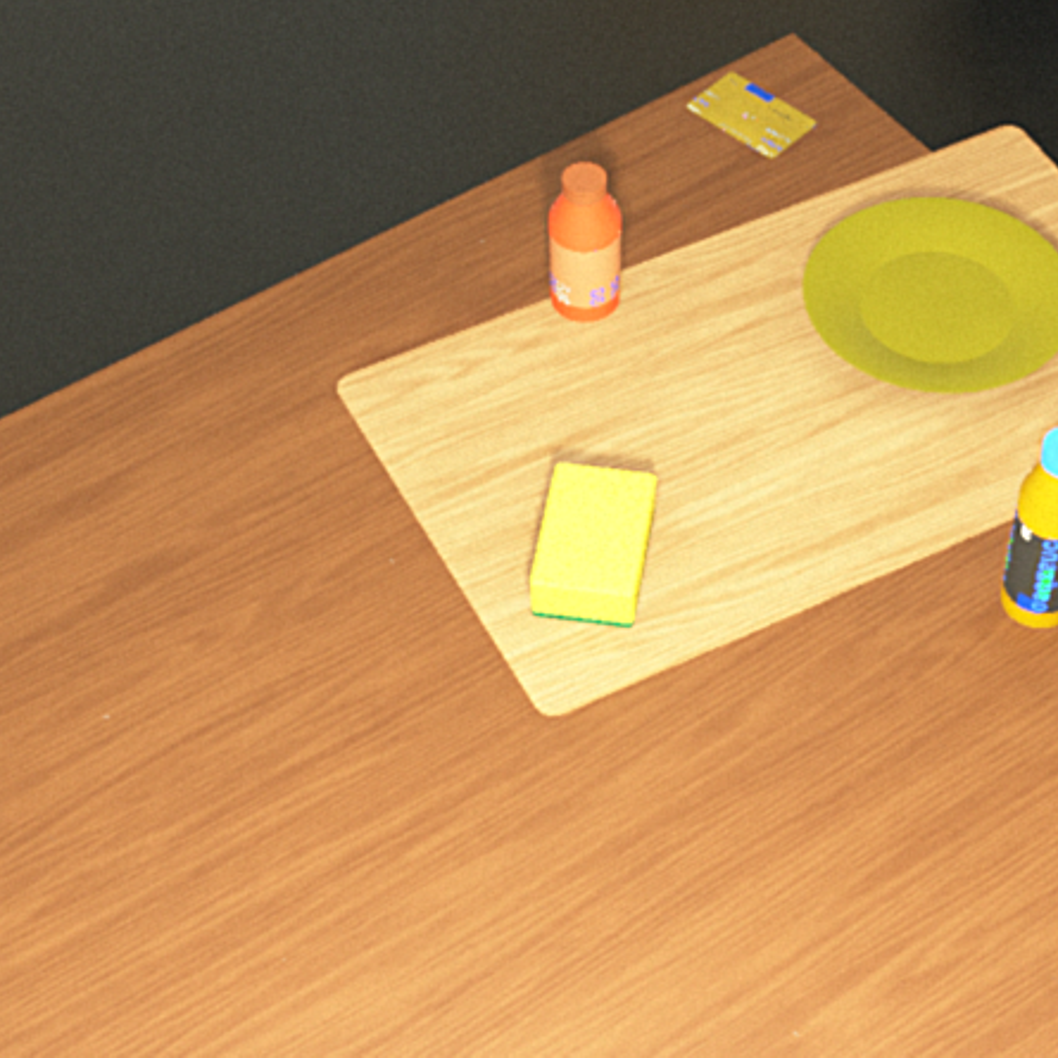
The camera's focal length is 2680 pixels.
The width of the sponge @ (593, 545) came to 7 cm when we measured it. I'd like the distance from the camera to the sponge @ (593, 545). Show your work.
True size = 7.0 cm, as given
Edges: (541, 536), (644, 555)
Size in pixels = sqrt((644 - 541)**2 + (555 - 536)**2) = 105 px
Depth = focal length * true size / size in pixels = 2680 * 7.0 / 105 = 178.7 cm
